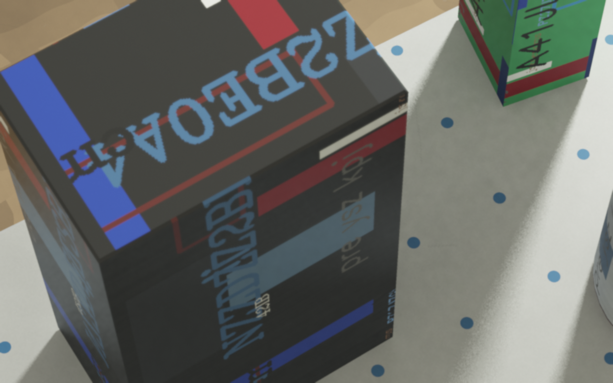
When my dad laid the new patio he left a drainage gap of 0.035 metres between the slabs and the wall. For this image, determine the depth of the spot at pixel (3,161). 1.476 metres
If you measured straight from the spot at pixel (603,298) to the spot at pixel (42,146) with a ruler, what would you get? 0.225 metres
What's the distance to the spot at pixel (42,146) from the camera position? 0.503 metres
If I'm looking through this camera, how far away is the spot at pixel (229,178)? 0.498 metres
